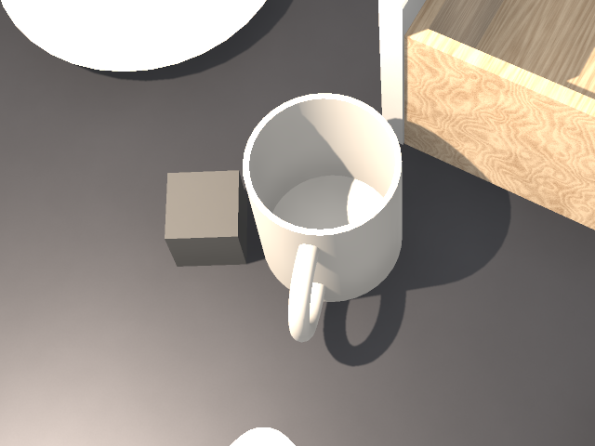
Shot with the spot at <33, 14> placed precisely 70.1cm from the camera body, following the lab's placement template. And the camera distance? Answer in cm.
70.1cm
